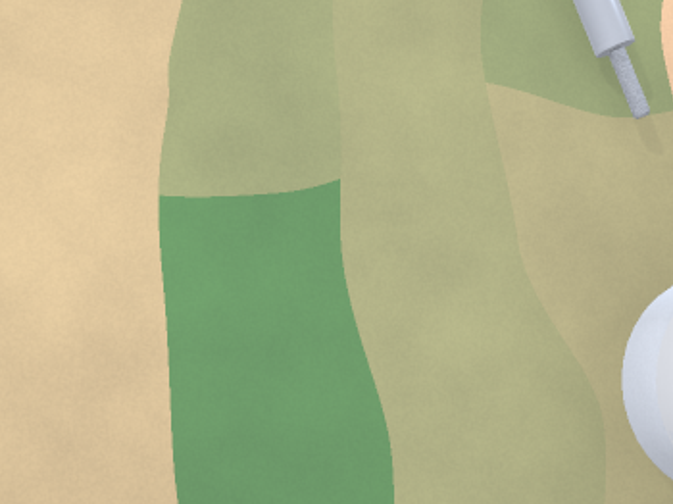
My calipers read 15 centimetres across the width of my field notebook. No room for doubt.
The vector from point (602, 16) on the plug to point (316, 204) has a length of 8 centimetres.
